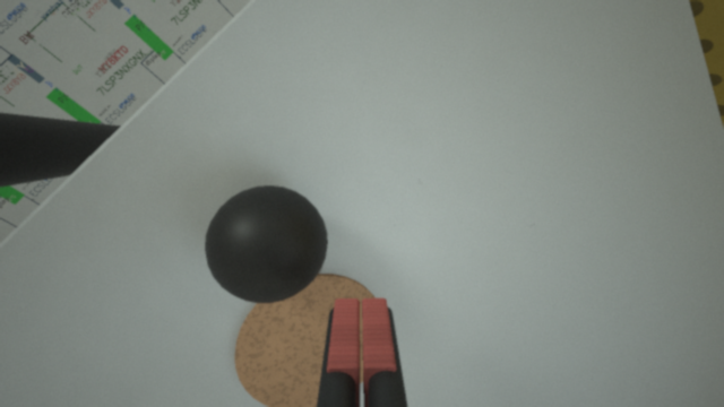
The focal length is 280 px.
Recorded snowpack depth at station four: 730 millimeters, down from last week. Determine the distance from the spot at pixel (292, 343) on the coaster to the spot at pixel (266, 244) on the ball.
101 millimeters or so.

